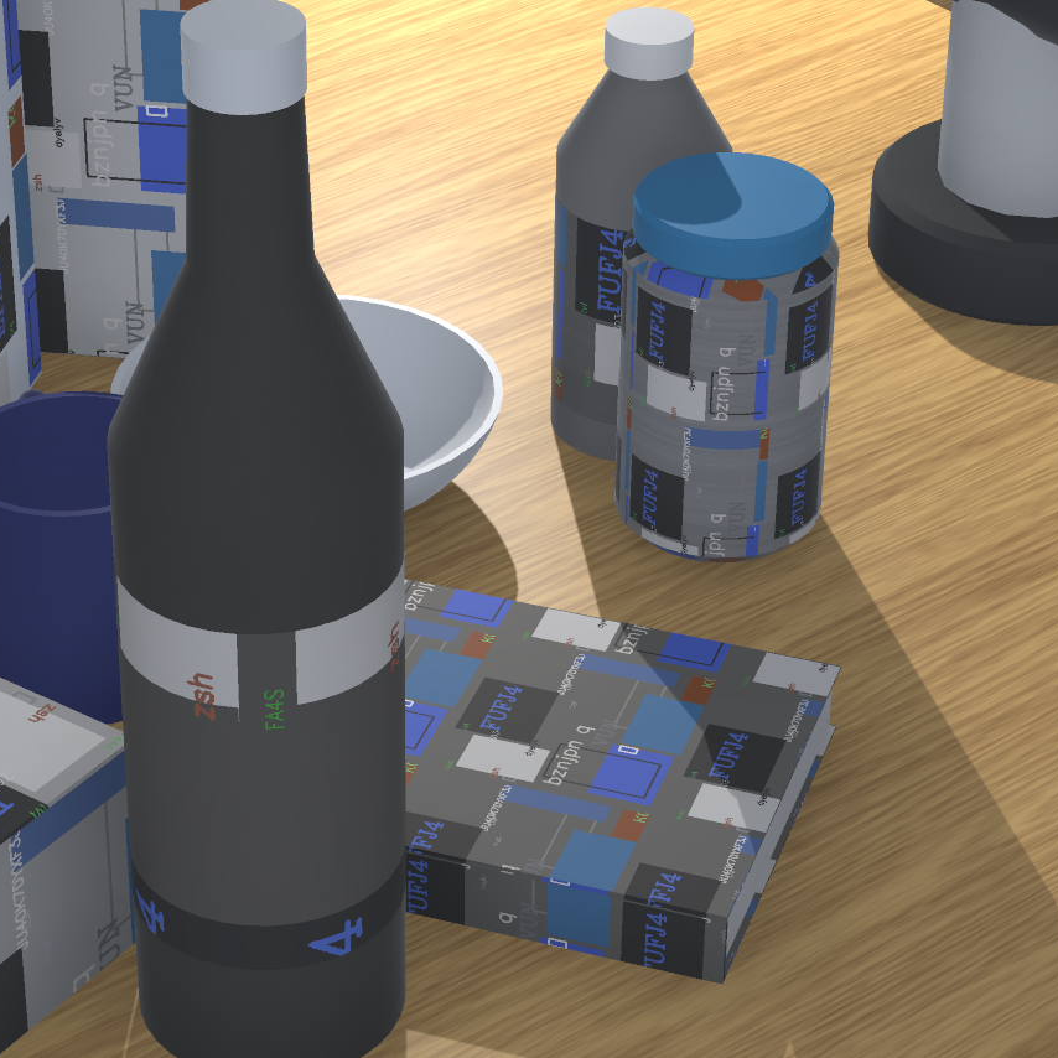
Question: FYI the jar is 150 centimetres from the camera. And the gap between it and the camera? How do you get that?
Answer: Distance = 150.0 cm (your figure)
Answer: 150.0 cm
